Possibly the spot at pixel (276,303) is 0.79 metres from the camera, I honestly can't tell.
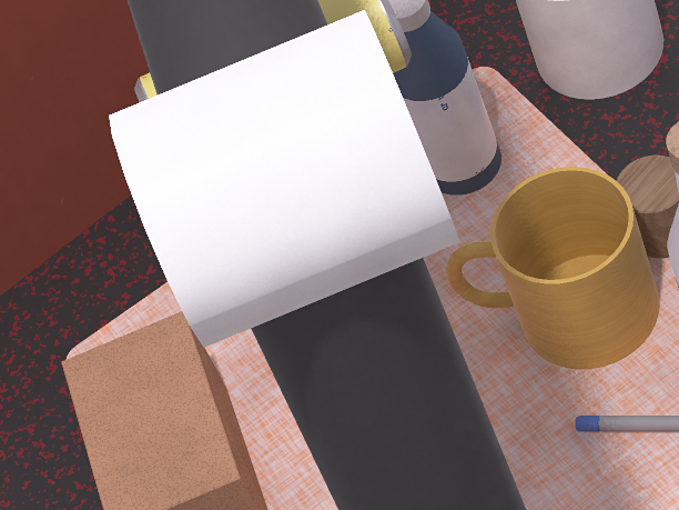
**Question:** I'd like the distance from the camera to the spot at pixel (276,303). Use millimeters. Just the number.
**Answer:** 877

